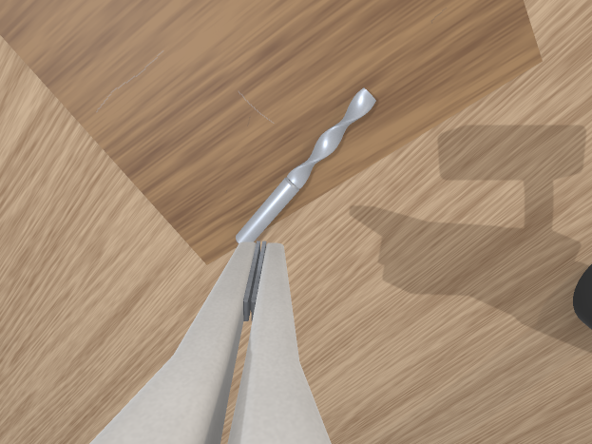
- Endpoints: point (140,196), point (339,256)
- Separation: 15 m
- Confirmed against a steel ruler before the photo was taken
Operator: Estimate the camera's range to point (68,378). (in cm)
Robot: Around 29 cm
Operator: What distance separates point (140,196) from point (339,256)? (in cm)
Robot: I think there's been a mix-up: it looks like 15 cm, not 15 m.
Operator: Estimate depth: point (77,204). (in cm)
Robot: Around 22 cm
